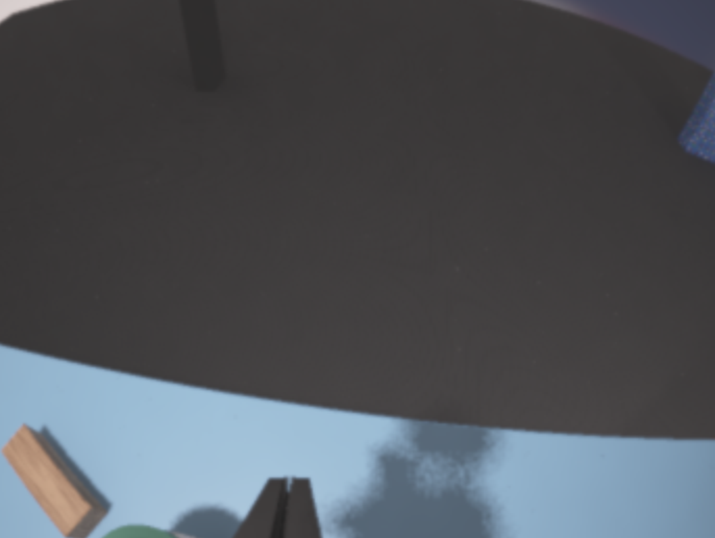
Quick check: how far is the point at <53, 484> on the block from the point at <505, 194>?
65.4 in
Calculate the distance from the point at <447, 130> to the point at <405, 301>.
37.4 in
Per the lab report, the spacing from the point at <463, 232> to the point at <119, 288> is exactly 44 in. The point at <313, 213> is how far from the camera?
56.9 in
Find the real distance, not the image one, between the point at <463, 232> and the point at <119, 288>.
44 in
